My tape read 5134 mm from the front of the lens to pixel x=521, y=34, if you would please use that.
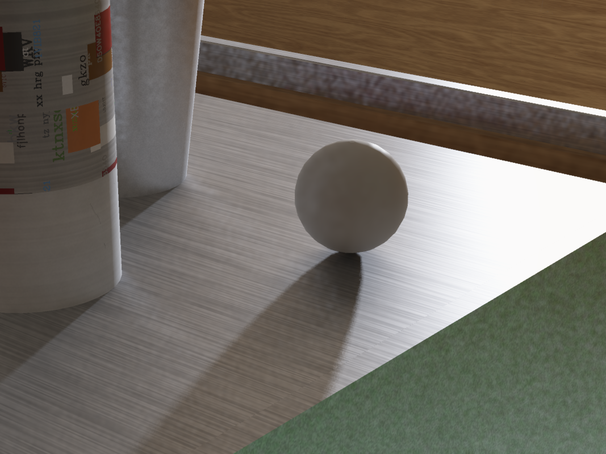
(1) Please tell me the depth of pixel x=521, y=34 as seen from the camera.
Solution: 5134 mm
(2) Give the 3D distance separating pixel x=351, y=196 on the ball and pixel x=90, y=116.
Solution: 126 mm
